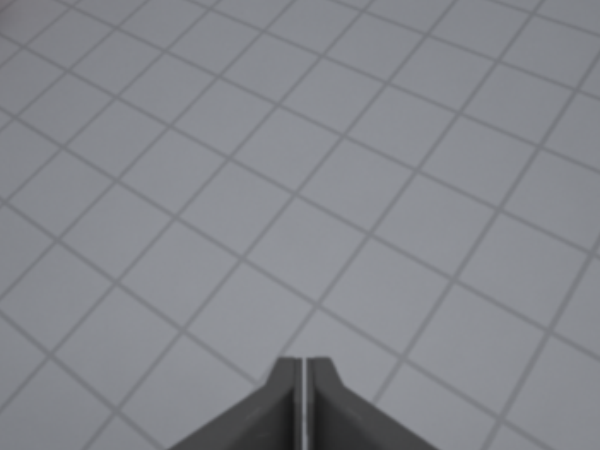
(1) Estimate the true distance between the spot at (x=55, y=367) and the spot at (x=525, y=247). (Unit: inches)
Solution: About 7.7 inches apart.
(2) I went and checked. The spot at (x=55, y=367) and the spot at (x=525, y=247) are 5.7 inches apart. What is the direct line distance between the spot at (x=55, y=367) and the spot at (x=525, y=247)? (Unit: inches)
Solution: It comes to 5.7 inches.
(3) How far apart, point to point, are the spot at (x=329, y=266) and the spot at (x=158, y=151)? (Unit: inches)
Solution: 3.1 inches
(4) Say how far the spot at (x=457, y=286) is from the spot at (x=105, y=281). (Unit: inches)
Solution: 4.3 inches
